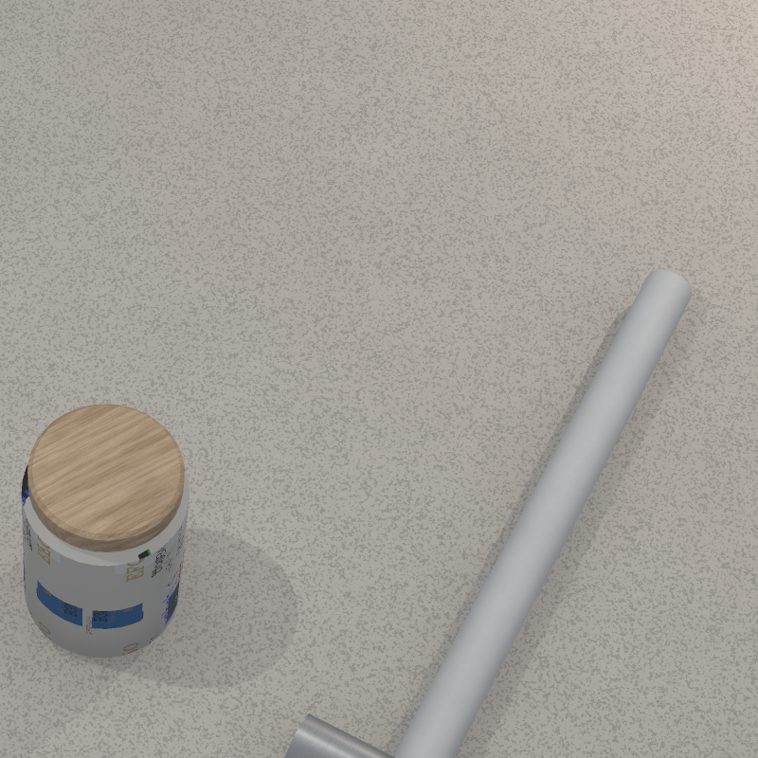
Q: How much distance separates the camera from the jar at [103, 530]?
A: 99.2 cm
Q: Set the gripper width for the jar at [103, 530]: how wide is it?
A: 7.2 cm
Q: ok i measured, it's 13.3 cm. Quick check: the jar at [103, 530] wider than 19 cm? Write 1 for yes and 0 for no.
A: 0
